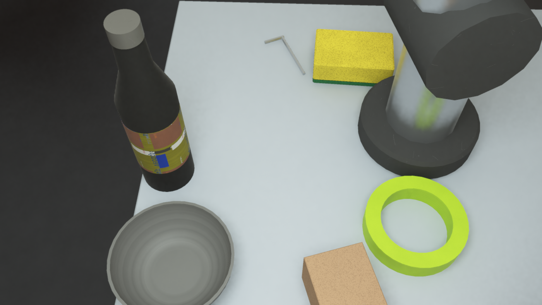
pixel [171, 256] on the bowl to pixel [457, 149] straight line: 13 in
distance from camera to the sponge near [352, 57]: 27 in
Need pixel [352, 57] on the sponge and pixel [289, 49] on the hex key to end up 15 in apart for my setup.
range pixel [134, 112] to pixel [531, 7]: 68 in
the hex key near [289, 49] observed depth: 29 in
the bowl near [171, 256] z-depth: 22 in
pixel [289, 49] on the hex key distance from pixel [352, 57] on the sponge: 4 in
